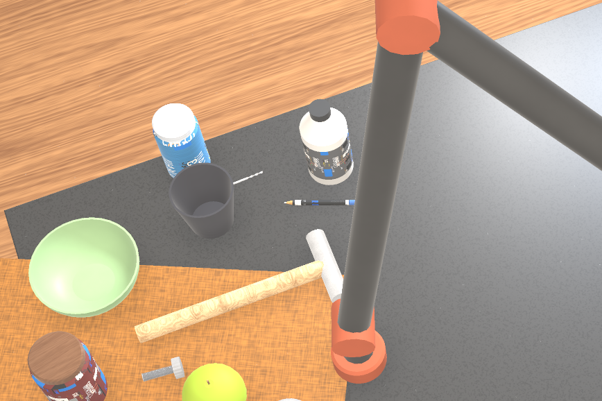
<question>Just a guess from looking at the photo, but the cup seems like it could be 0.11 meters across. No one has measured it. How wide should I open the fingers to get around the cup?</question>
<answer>~0.09 meters</answer>
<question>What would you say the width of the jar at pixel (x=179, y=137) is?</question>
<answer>~0.06 meters</answer>
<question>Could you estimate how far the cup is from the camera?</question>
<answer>~1.98 meters</answer>
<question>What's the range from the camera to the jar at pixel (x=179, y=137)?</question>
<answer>~1.91 meters</answer>
